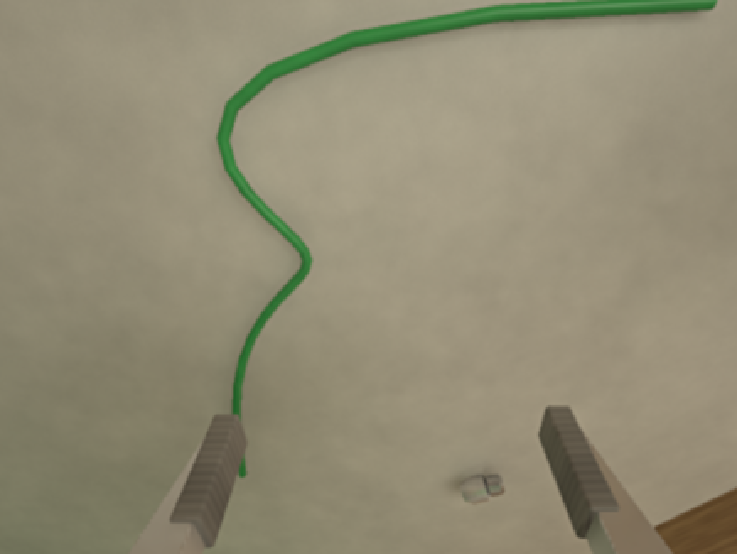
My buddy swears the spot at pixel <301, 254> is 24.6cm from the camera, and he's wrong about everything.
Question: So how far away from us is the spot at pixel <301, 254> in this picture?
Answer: approximately 21.9cm

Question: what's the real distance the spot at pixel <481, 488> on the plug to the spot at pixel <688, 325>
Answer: approximately 19.4cm

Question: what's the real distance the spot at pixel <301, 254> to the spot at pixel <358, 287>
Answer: approximately 4cm

